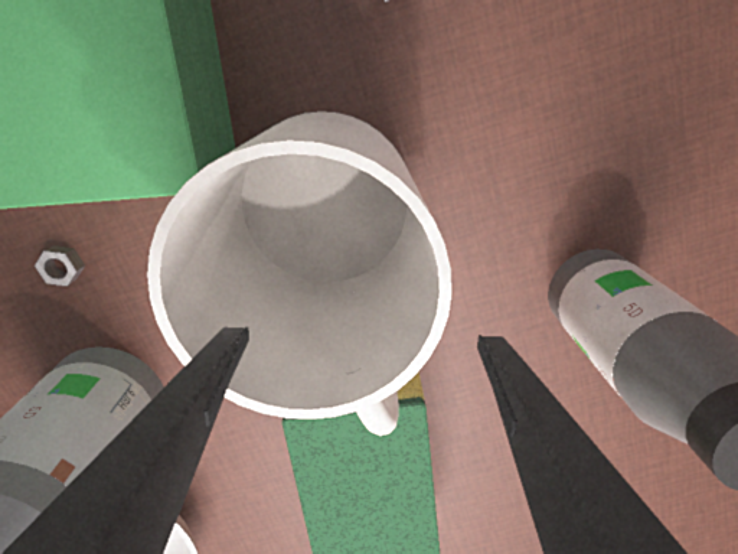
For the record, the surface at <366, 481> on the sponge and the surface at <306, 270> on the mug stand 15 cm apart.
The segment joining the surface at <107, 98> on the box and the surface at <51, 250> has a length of 14 cm.
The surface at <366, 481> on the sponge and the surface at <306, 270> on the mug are 15 cm apart.
